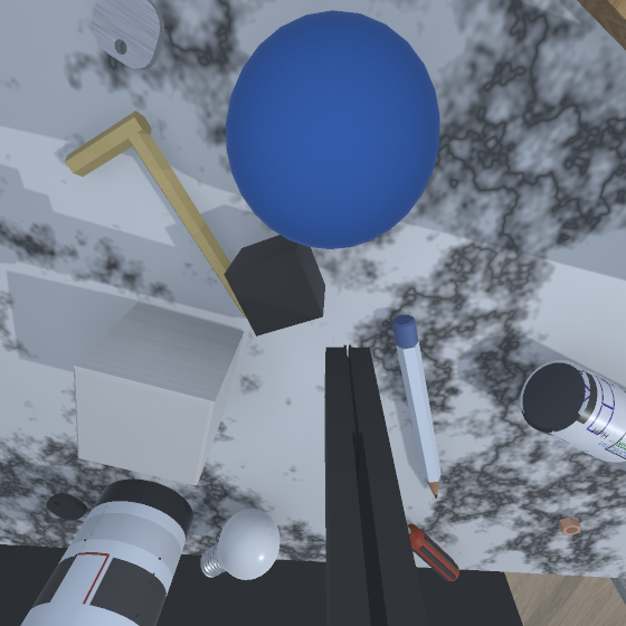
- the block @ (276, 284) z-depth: 0.129m
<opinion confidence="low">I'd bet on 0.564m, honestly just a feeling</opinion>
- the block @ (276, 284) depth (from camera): 0.129m
